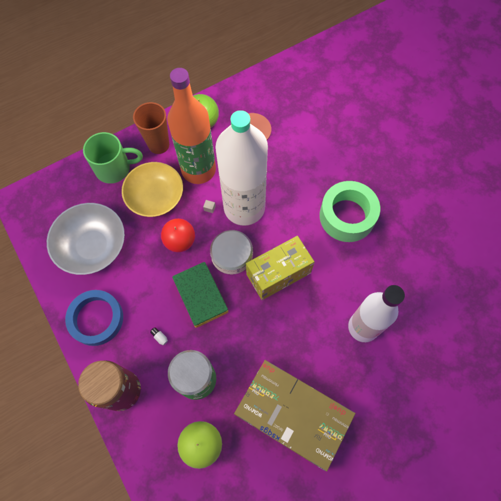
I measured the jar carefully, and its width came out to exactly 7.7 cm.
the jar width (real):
7.7 cm
